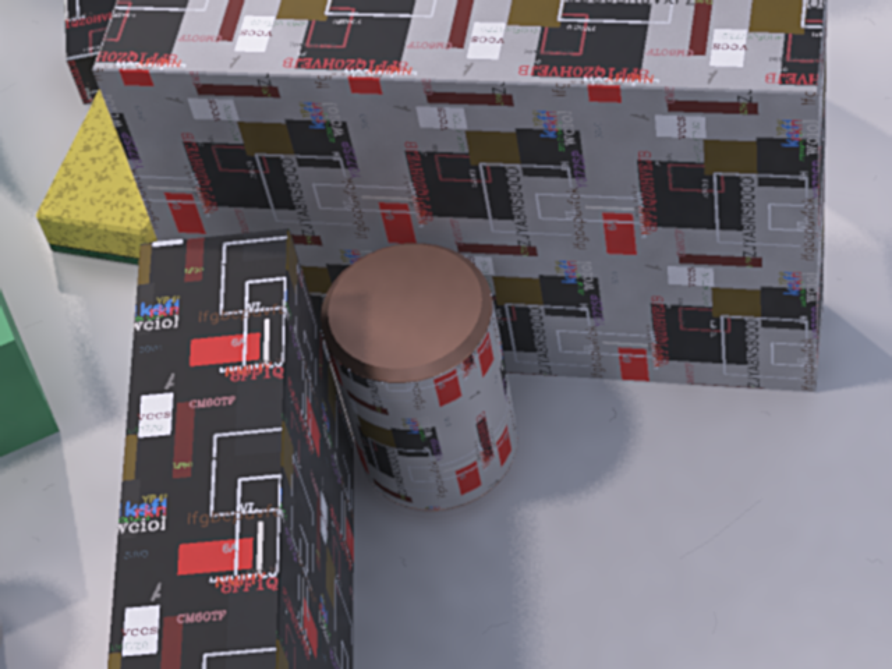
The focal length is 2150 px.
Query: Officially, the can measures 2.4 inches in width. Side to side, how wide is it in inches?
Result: 2.4 inches
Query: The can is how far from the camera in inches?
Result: 30 inches
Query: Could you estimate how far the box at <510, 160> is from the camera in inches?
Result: 29.9 inches
